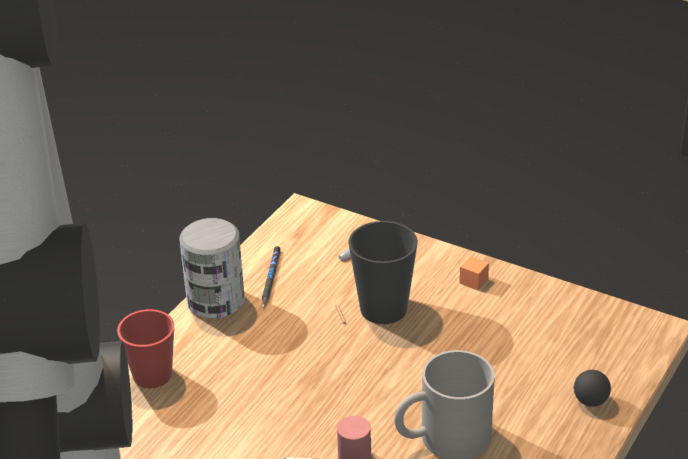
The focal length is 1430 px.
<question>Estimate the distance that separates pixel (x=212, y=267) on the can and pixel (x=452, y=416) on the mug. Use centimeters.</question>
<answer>approx. 37.5 centimetres</answer>
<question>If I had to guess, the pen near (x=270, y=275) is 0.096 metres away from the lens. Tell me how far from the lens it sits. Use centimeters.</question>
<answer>approx. 186.8 centimetres</answer>
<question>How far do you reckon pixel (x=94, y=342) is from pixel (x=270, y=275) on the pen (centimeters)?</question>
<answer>approx. 78.6 centimetres</answer>
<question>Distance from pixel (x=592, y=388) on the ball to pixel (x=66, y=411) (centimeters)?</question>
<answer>approx. 61.2 centimetres</answer>
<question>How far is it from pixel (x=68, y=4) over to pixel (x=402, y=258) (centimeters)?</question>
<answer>approx. 259.1 centimetres</answer>
